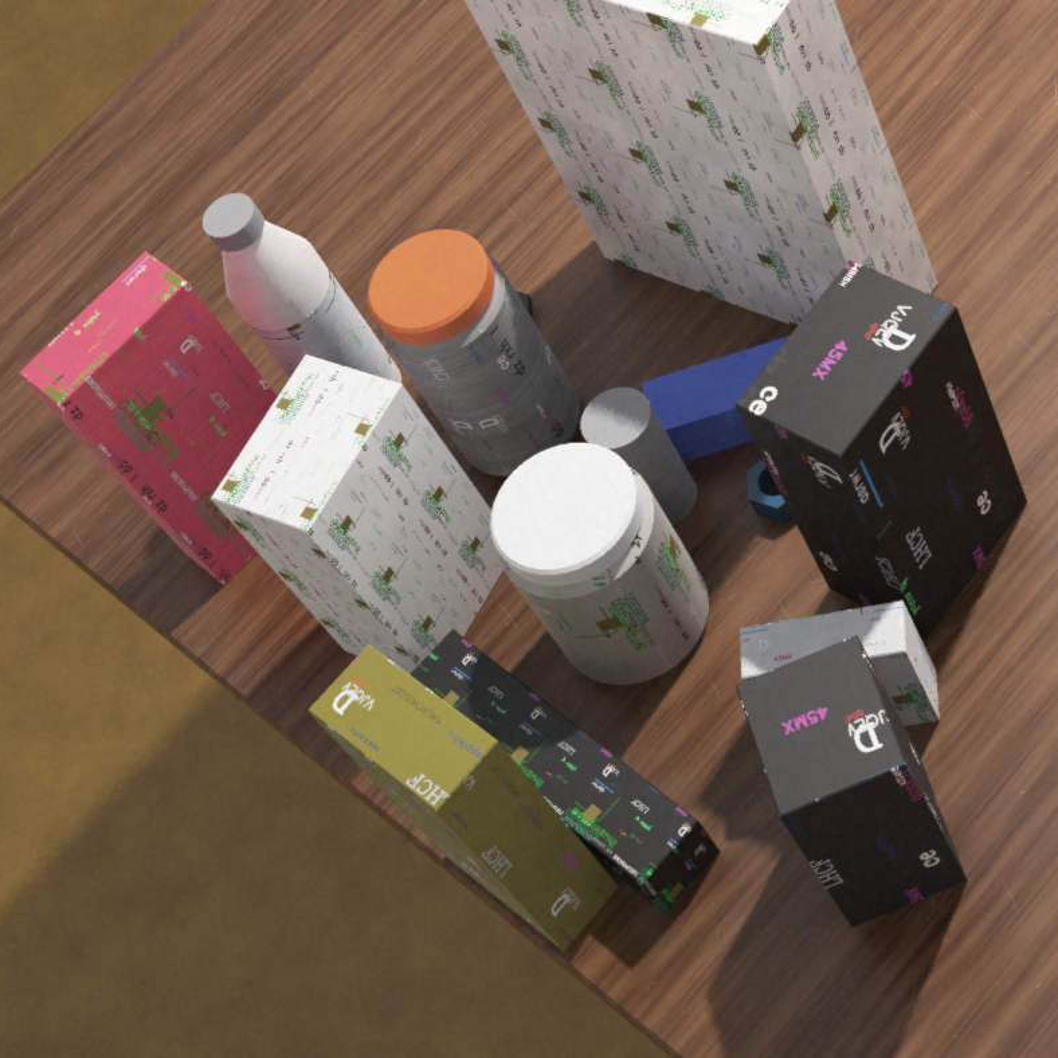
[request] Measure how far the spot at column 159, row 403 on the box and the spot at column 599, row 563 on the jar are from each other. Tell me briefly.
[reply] approx 275 millimetres
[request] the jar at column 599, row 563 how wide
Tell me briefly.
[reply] Just about 81 millimetres.
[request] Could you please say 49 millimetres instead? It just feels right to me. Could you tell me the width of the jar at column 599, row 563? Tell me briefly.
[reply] roughly 81 millimetres
